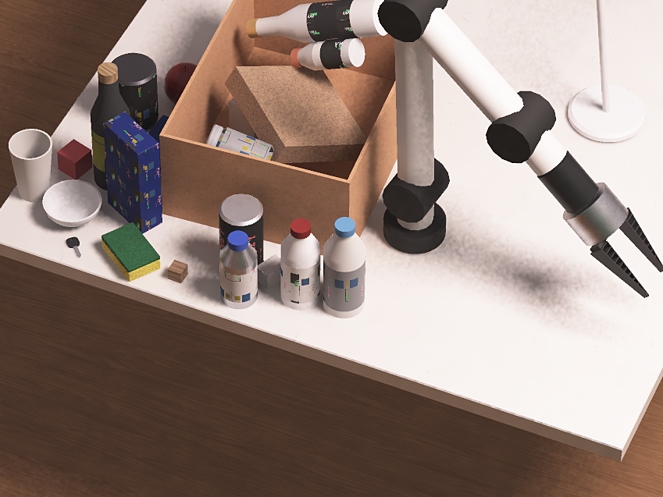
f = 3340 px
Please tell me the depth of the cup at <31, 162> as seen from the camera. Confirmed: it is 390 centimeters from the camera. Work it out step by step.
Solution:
Depth ≈ 390.0 cm (as stated)
So the depth is 390.0 cm.
